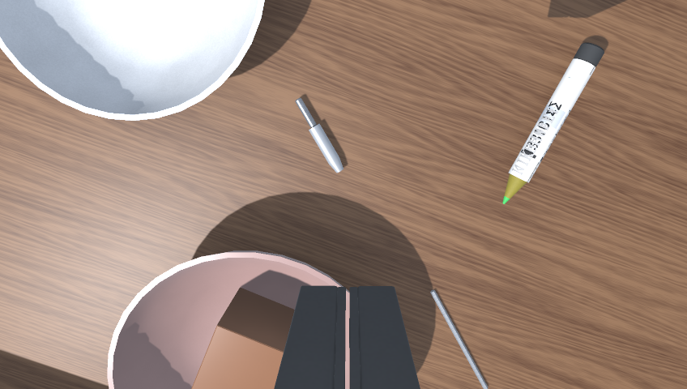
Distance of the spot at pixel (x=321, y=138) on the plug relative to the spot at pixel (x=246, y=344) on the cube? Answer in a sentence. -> The distance from the spot at pixel (x=246, y=344) on the cube to the spot at pixel (x=321, y=138) on the plug is 0.119 m.
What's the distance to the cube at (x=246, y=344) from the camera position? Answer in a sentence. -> The distance from the camera to the cube at (x=246, y=344) is 0.24 m.
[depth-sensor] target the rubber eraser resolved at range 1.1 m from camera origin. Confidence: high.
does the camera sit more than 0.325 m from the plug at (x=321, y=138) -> No
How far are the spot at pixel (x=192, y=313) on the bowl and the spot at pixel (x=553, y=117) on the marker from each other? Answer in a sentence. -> Between the spot at pixel (x=192, y=313) on the bowl and the spot at pixel (x=553, y=117) on the marker, the distance is 0.241 m.
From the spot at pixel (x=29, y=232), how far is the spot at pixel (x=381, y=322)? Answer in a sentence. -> From the spot at pixel (x=29, y=232) to the spot at pixel (x=381, y=322) it is 0.287 m.
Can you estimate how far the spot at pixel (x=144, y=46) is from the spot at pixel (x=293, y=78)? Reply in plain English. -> Straight-line distance, the spot at pixel (x=293, y=78) to the spot at pixel (x=144, y=46): 0.084 m.
